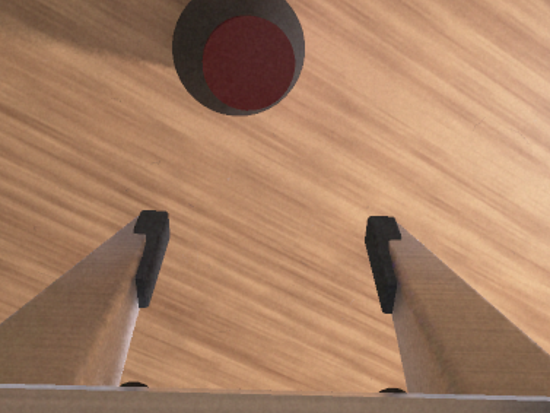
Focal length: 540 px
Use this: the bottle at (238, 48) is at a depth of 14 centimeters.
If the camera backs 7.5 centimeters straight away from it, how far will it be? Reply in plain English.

That comes to 21.5 centimeters.

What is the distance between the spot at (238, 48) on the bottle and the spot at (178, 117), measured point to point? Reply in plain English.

It comes to 15 centimeters.

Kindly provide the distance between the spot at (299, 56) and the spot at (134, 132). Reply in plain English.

13.5 centimeters

